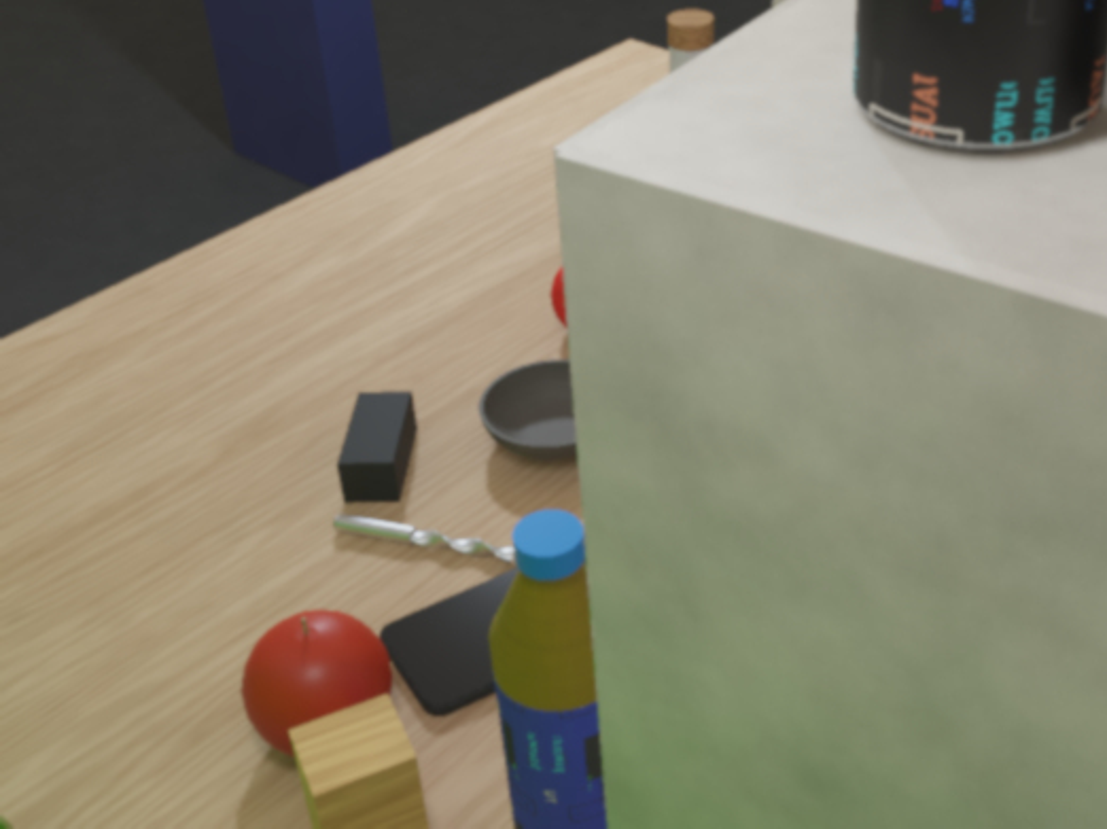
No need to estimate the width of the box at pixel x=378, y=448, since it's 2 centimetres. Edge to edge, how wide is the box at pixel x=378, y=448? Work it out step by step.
True size = 2.0 cm (from the question)
There's nothing to calculate: the width is 2.0 cm.
